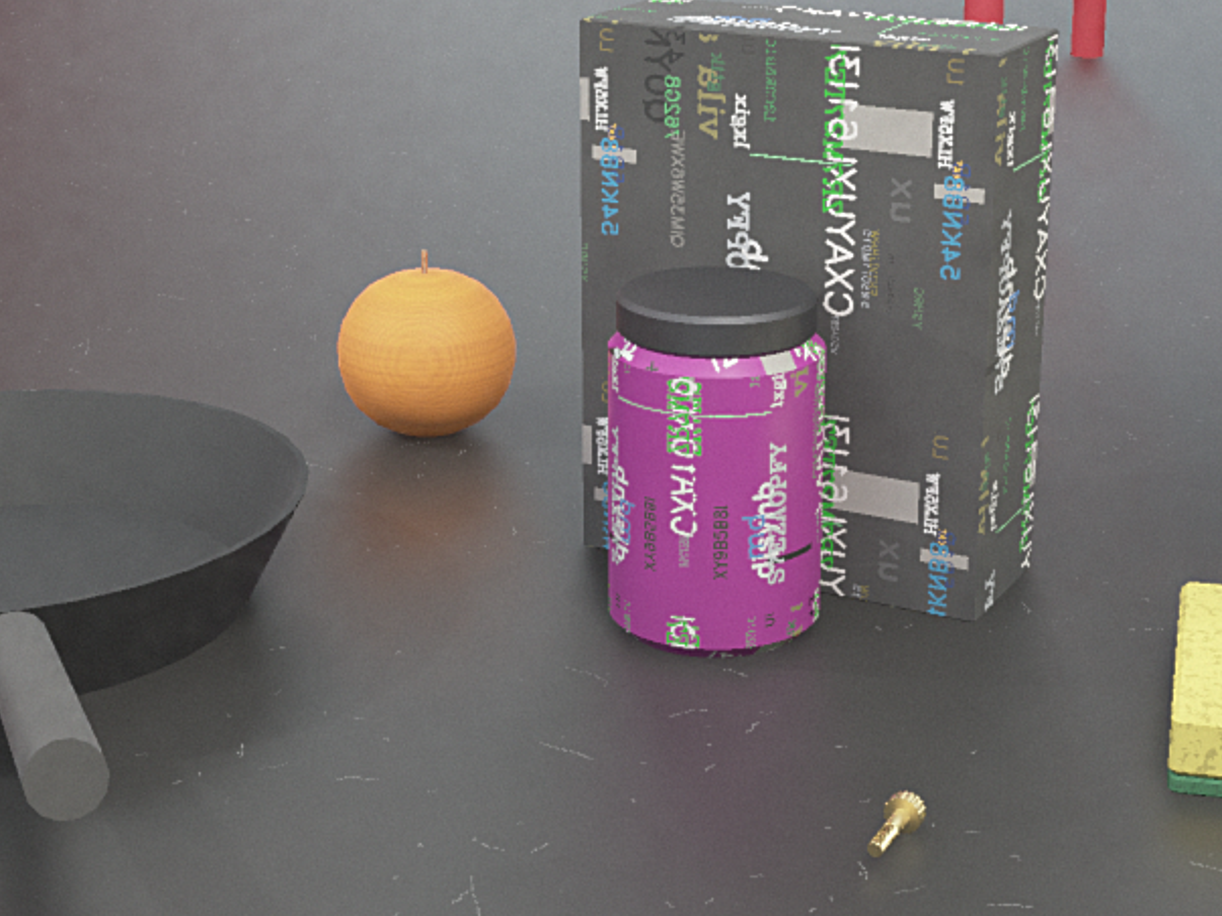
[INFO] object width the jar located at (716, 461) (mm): 75
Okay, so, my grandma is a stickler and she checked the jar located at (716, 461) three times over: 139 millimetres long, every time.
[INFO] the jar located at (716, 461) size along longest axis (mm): 139
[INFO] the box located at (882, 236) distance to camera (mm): 840
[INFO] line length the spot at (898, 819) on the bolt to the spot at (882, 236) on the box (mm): 227
